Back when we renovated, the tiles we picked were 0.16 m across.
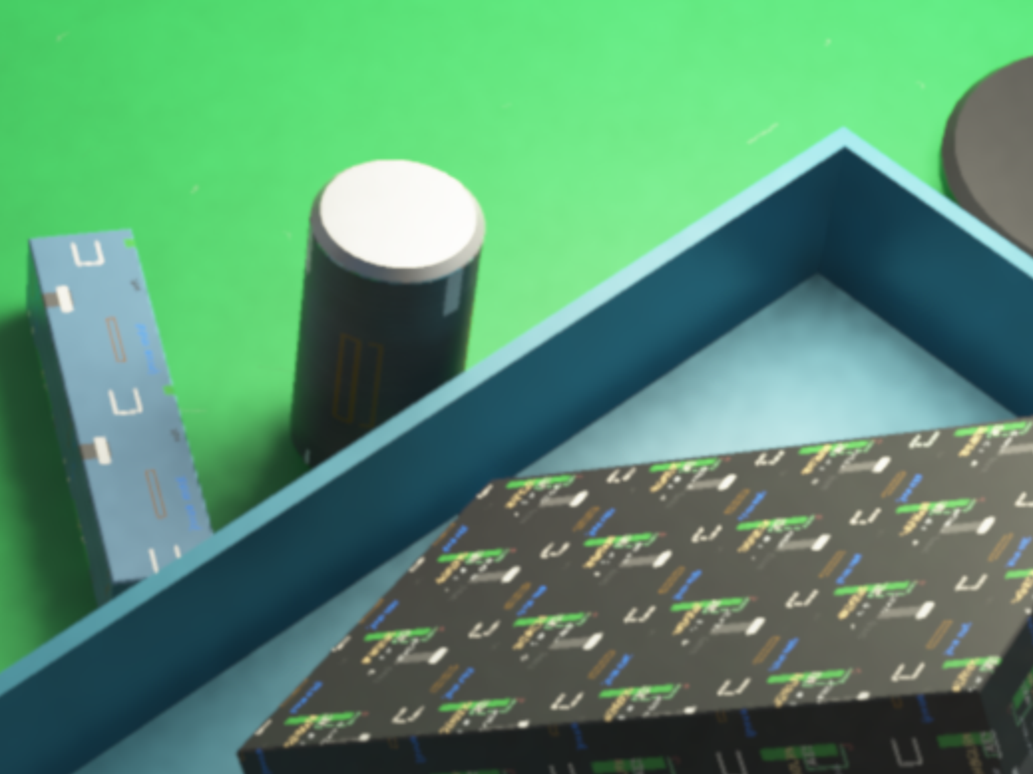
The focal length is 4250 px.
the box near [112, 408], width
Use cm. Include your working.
Depth ~ 162.6 cm
Endpoints: (56, 425), (174, 397)
Span in pixels = sqrt((174 - 56)**2 + (425 - 397)**2) = 121 px
Real span = depth * span in pixels / focal length = 162.6 * 121 / 4250 = 4.6 cm
